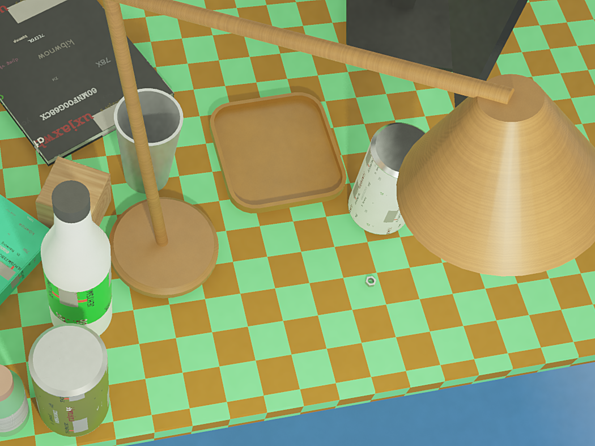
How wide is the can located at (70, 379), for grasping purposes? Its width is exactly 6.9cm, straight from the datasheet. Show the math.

True size ≈ 6.9 cm, as given
There's nothing to calculate: the width is 6.9 cm.
